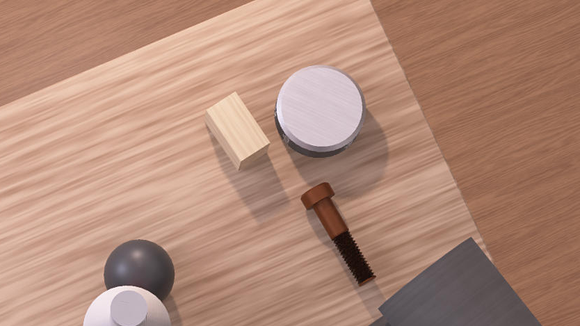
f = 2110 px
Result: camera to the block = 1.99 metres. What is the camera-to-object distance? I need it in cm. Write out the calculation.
Distance from the camera ≈ 199.0 cm (your figure)
No estimate is needed, so the answer is 199.0 cm.
